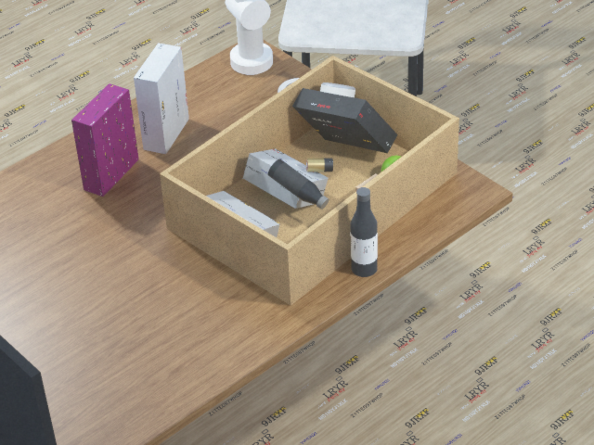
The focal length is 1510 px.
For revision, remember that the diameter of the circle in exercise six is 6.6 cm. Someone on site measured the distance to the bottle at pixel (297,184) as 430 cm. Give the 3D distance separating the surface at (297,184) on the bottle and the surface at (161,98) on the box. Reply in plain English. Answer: The direct distance between the surface at (297,184) on the bottle and the surface at (161,98) on the box works out to 55 cm.
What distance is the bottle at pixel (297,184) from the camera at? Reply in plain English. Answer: Measured from the camera, the bottle at pixel (297,184) is 430 cm away.
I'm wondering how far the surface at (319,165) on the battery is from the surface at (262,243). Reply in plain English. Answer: In the real scene, the surface at (319,165) on the battery and the surface at (262,243) are separated by 43 cm, point to point.
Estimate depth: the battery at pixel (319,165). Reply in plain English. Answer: The battery at pixel (319,165) sits 443 cm from the camera.
